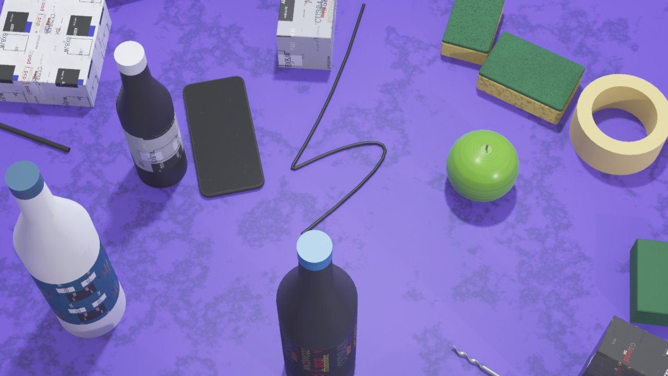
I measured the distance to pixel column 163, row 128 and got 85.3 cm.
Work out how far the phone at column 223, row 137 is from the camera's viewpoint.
Around 94.5 cm
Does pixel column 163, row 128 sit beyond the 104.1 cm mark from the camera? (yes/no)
No
